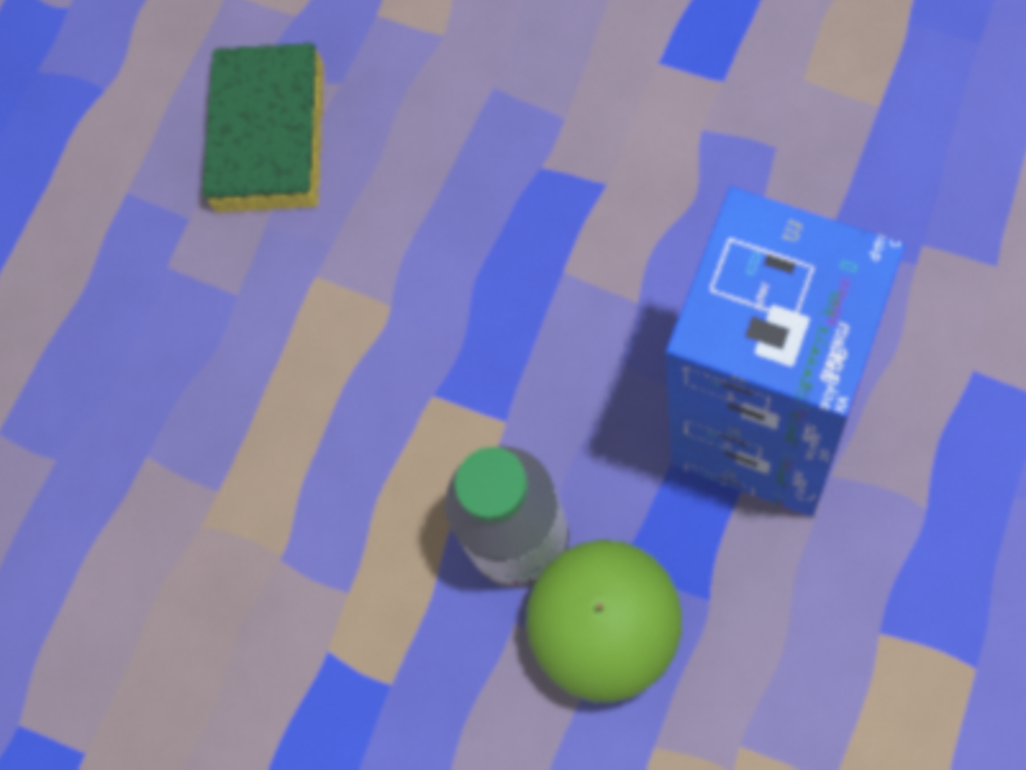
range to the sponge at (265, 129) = 863 millimetres
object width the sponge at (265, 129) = 62 millimetres
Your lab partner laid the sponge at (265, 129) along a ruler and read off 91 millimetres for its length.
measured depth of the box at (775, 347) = 613 millimetres
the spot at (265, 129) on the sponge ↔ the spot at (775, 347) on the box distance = 351 millimetres
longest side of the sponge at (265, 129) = 91 millimetres
